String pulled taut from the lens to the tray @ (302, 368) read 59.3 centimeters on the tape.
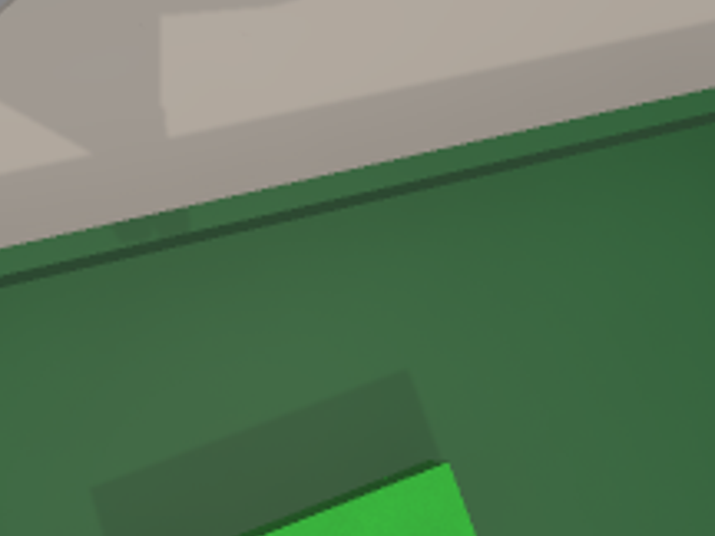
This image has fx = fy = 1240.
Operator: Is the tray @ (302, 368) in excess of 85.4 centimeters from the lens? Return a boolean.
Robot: False
